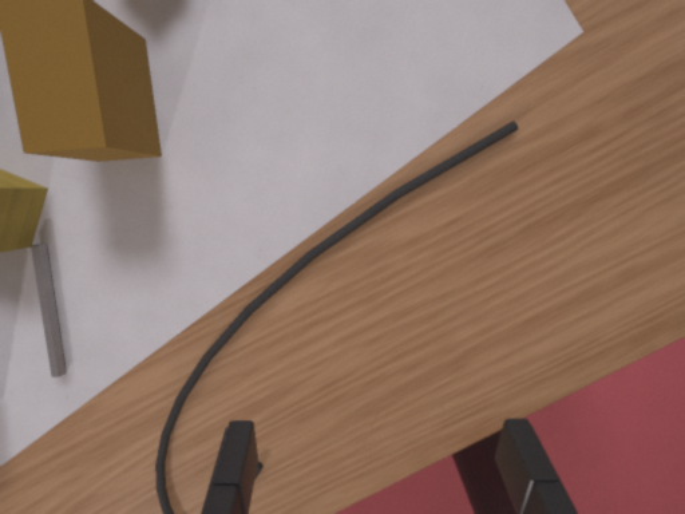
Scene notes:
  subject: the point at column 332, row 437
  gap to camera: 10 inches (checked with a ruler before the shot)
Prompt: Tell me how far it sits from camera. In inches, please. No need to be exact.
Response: 10 inches

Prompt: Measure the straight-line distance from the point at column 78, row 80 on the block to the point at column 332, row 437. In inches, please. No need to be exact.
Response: 9 inches

